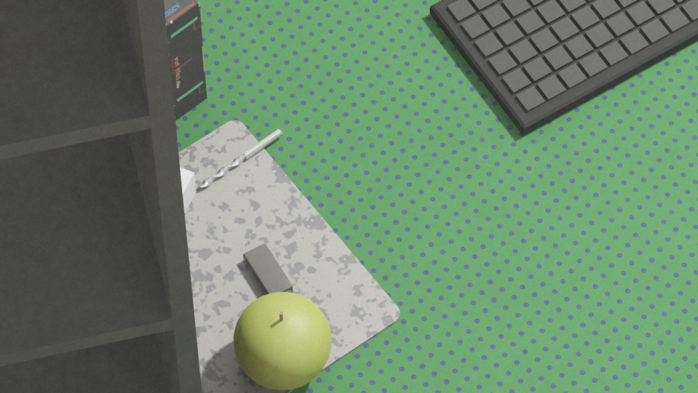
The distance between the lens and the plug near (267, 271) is 2.26 meters.
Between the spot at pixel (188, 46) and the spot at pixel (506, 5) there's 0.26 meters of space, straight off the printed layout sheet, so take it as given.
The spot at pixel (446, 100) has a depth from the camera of 2.33 meters.
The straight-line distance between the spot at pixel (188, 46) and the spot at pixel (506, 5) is 0.26 meters.
